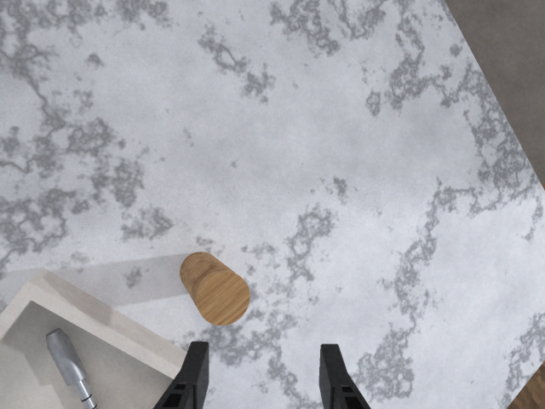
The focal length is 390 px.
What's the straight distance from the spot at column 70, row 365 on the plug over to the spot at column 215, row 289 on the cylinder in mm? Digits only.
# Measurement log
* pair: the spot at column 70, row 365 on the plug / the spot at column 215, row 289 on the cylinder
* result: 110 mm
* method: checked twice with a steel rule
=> 110
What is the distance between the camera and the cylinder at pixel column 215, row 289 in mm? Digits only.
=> 203
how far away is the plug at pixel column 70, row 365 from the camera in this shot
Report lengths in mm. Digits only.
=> 236
